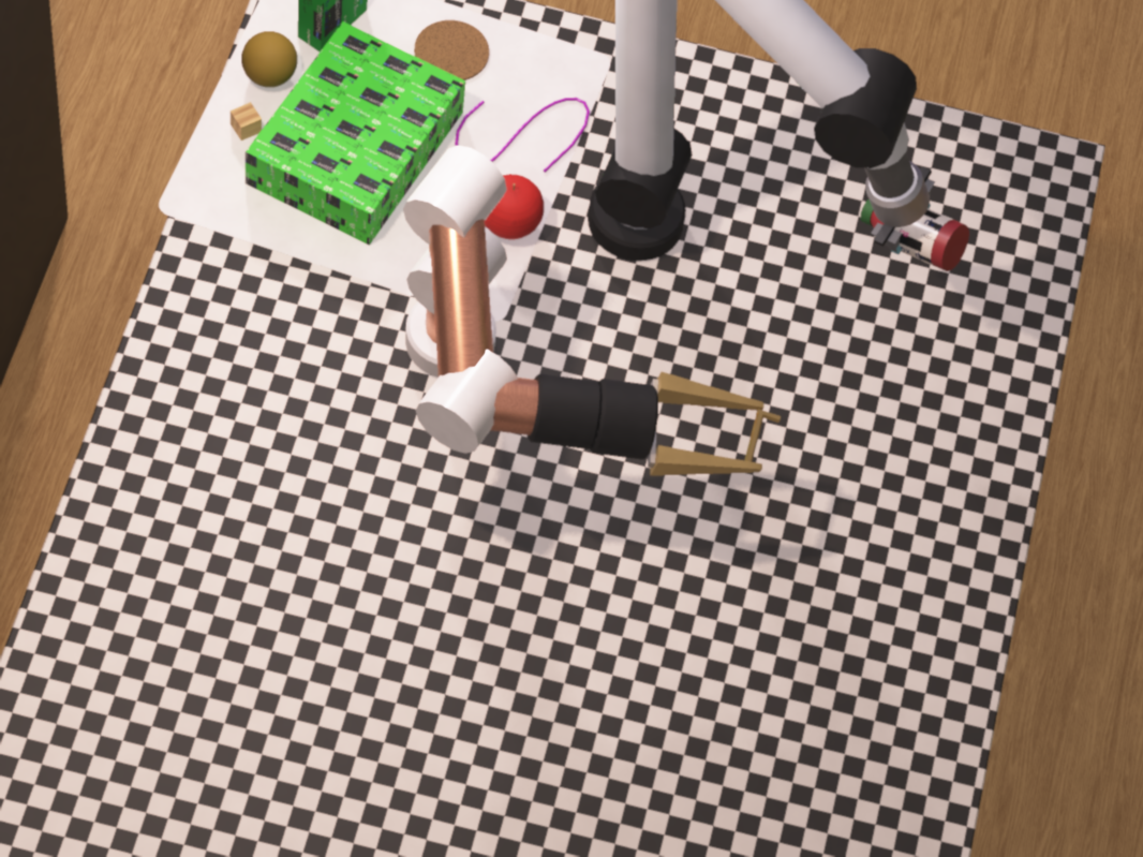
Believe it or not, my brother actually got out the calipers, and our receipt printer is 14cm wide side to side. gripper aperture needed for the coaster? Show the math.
Depth ≈ 391.1 cm
Opposite edges: (422, 30), (487, 62)
Apparent size = √((487 - 422)² + (62 - 30)²) = 72 px
Focal length ≈ 3230 px
True size = depth × apparent size / focal length = 391.1 × 72 / 3230 = 8.7 cm
